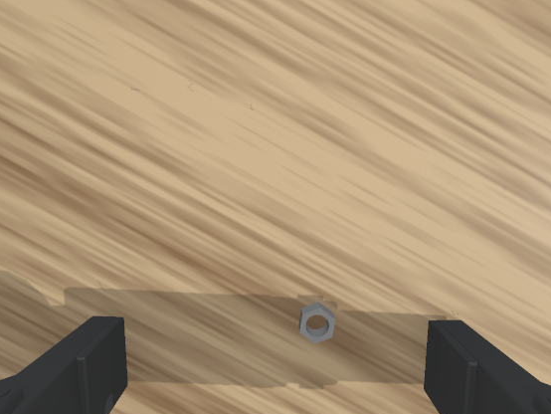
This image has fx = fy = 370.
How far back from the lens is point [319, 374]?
About 4.4 inches from the camera.
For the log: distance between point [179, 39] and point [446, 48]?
They're about 2.9 inches apart.
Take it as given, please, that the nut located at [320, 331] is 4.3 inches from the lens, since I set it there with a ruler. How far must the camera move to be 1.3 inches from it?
Going by the figure you gave, it's 3 inches.
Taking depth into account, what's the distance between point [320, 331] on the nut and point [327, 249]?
It comes to 1 inch.
